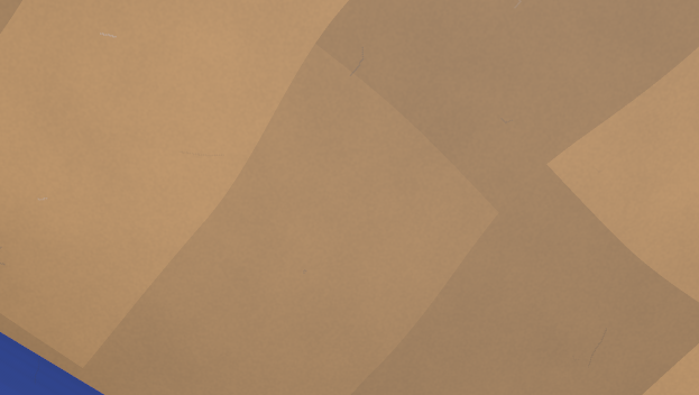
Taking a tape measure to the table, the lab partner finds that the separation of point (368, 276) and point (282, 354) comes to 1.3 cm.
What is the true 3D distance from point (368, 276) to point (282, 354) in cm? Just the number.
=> 1.3
